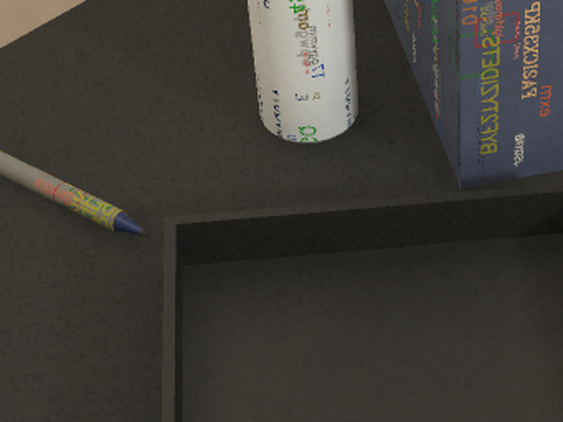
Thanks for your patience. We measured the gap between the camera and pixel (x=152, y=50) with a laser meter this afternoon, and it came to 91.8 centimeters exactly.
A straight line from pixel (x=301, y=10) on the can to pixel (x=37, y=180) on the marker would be 16.4 centimeters long.
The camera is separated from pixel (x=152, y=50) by 91.8 centimeters.
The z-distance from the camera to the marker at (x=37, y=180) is 83 centimeters.
